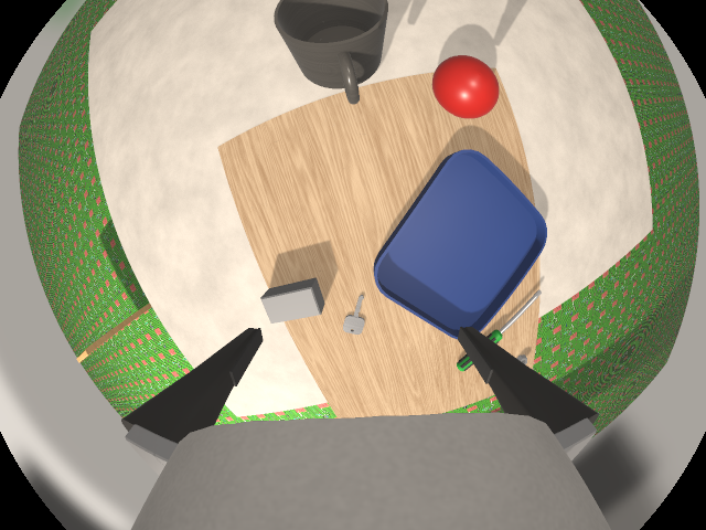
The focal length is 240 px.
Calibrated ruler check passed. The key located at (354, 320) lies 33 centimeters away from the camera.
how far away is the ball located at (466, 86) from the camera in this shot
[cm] 17.5
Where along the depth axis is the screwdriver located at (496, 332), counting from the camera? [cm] 31.8
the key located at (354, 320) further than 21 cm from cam yes
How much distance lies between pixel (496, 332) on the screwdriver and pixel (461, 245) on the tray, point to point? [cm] 15.5
